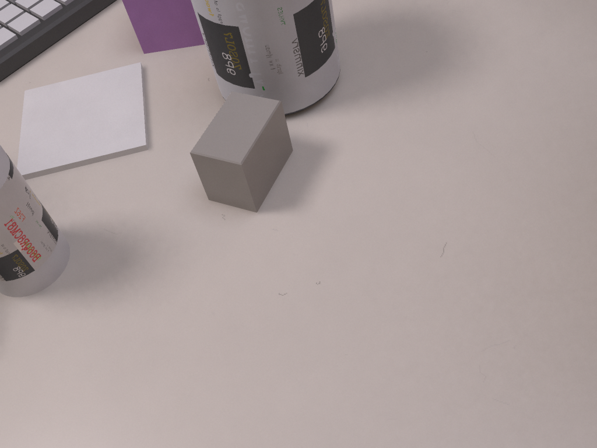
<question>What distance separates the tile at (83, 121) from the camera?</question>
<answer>42.3 centimeters</answer>
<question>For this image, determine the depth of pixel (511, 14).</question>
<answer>42.9 centimeters</answer>
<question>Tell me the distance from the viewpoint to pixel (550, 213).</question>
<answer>33.6 centimeters</answer>
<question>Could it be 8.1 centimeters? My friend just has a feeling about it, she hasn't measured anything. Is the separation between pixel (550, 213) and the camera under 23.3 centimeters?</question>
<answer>No</answer>
